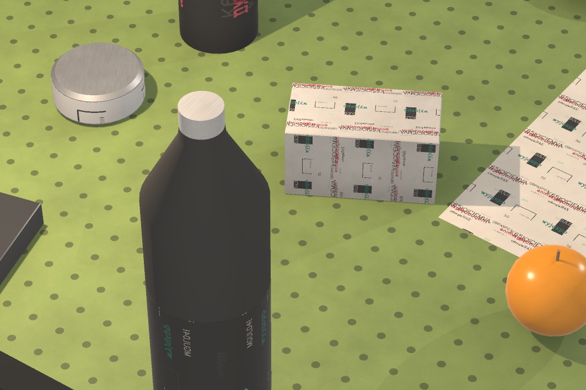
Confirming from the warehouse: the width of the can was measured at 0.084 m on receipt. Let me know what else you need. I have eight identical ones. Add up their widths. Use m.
0.672

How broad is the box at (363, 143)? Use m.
0.13

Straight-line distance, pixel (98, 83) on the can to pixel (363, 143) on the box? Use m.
0.264

